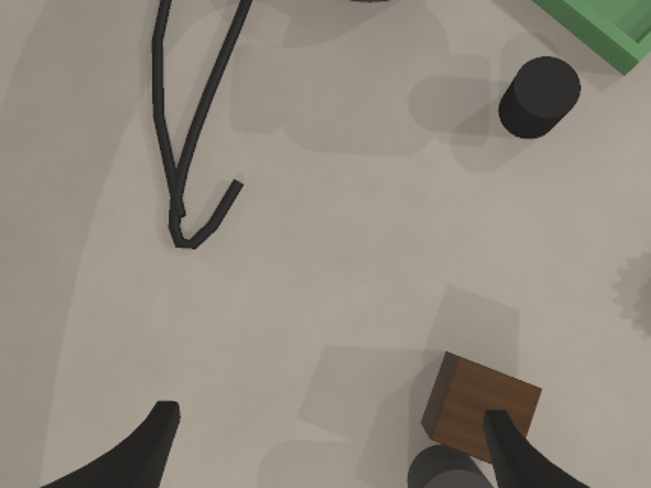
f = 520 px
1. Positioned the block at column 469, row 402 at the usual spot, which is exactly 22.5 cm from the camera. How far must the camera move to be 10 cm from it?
12.5 cm.
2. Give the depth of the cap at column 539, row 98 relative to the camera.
About 25 cm.
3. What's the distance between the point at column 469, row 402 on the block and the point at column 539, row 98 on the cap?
About 14.9 cm.
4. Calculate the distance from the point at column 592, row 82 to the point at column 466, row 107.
About 7 cm.
